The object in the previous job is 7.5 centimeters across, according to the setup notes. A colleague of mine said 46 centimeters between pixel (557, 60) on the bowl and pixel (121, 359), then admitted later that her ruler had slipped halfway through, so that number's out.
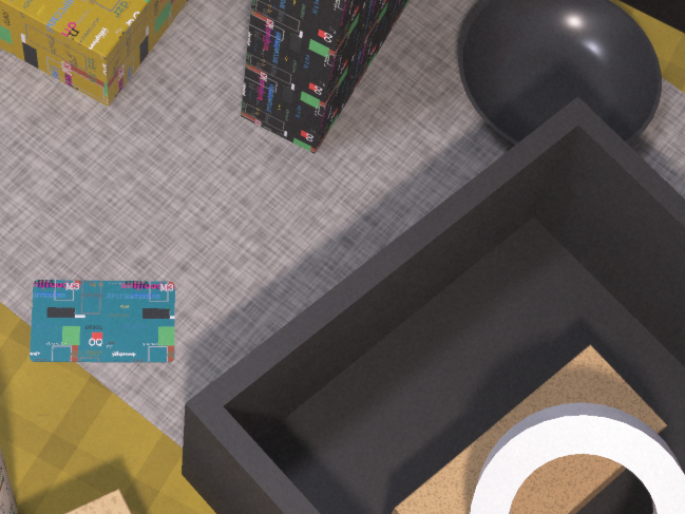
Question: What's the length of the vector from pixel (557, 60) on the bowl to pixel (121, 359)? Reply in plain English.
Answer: The vector from pixel (557, 60) on the bowl to pixel (121, 359) has a length of 37 centimeters.

